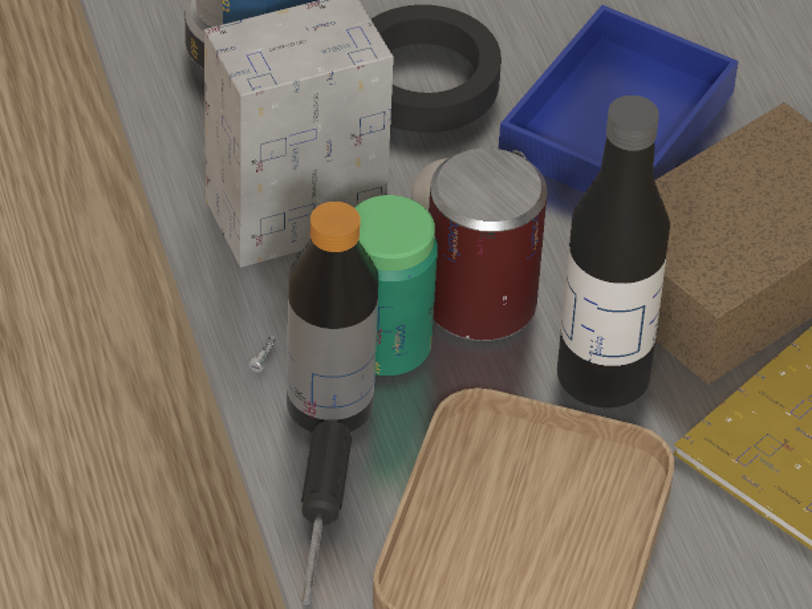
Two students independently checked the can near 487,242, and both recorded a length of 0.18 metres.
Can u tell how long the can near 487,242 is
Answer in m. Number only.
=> 0.18
